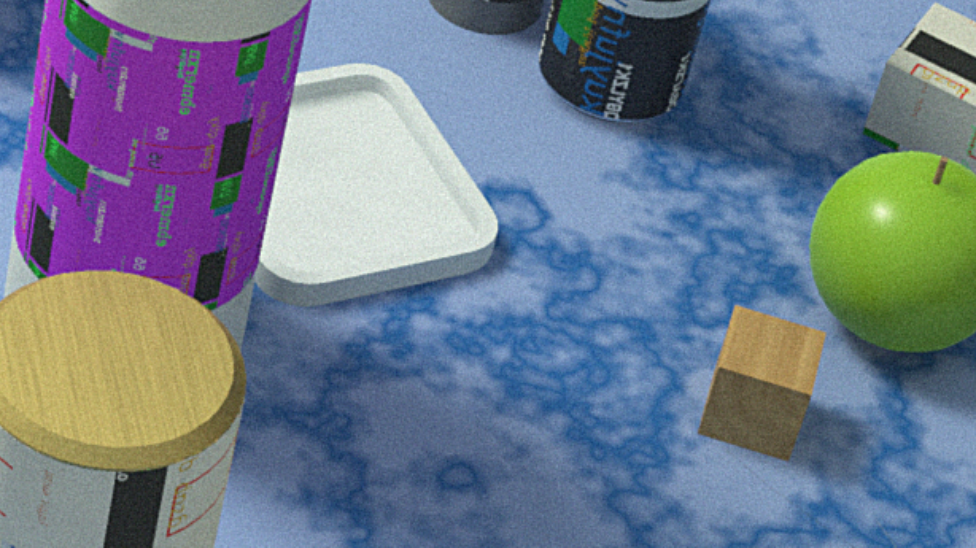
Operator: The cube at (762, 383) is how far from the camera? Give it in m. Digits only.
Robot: 1.085
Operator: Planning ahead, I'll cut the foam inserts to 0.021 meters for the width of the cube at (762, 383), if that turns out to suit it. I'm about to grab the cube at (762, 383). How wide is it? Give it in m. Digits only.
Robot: 0.03
